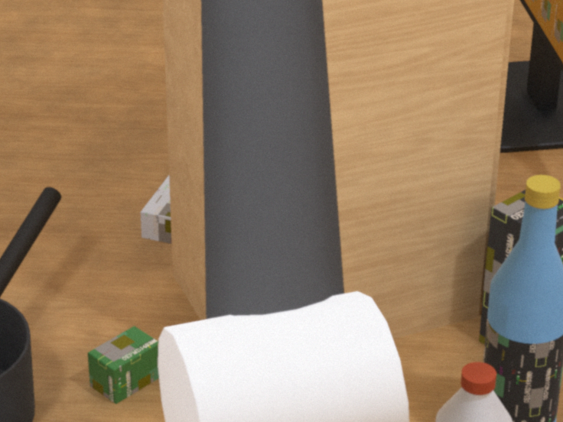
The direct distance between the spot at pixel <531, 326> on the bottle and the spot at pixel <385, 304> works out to 25.8 cm.
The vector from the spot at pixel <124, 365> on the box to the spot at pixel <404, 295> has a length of 30.9 cm.
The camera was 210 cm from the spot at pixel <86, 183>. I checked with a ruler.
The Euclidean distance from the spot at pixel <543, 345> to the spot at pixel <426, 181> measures 24 cm.
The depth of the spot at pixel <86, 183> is 210 cm.
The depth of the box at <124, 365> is 172.2 cm.
